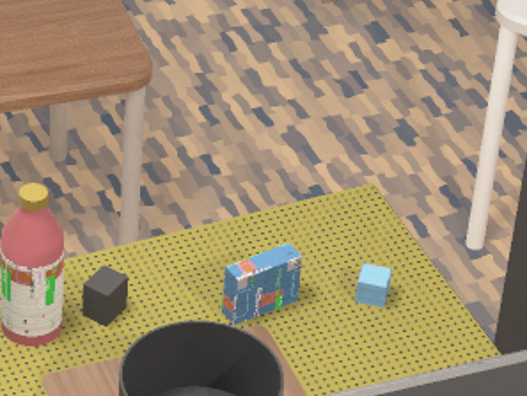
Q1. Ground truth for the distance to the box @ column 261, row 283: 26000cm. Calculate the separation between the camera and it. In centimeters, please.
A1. About 289cm, going by the photo. Is 26000cm a typo?

